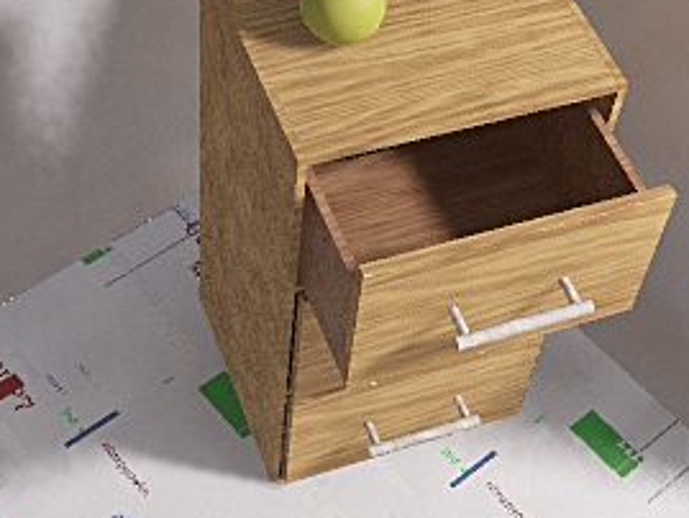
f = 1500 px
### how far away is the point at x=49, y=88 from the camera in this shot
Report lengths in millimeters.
The range from the camera to the point at x=49, y=88 is 1877 mm.

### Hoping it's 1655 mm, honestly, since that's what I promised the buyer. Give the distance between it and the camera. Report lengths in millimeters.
The camera sees the point at x=49, y=88 at a depth of 1877 mm.

